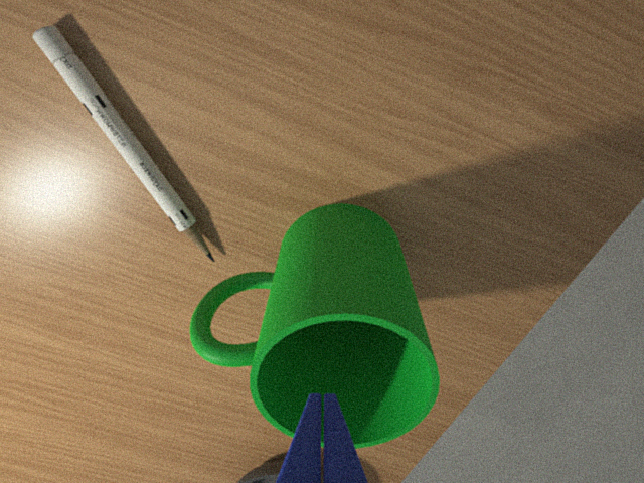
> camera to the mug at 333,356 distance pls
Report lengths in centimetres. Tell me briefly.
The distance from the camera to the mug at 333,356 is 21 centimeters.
21 centimeters from the camera.
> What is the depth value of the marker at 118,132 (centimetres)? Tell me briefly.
19.2 centimeters from the camera.
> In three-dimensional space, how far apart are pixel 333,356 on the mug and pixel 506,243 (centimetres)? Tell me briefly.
11.6 centimeters
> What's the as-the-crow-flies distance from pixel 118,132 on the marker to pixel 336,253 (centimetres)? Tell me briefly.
12.1 centimeters
